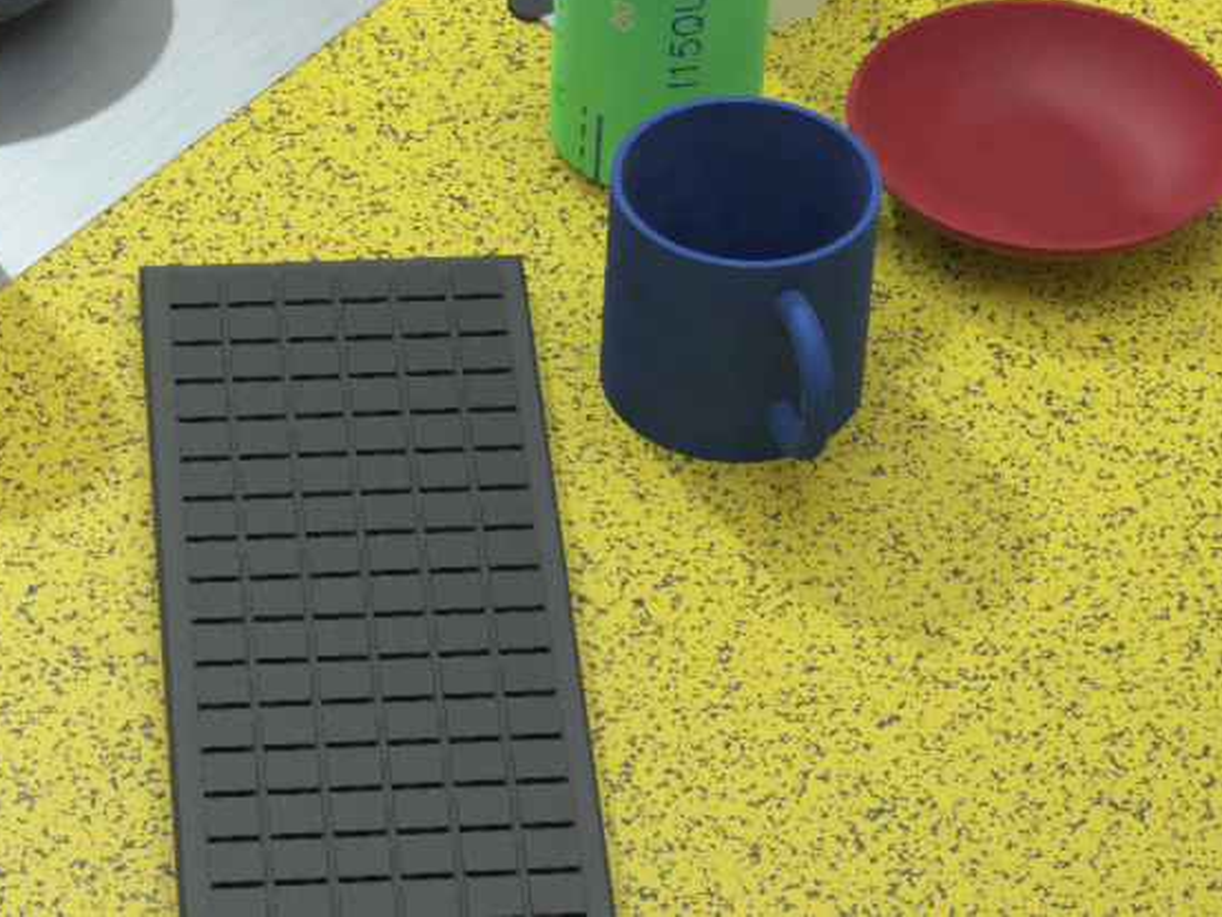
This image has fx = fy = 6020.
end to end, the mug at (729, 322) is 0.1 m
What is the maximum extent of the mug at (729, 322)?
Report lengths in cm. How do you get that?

Real size ~ 10.0 cm (from the question)
There's nothing to calculate: the length is 10.0 cm.
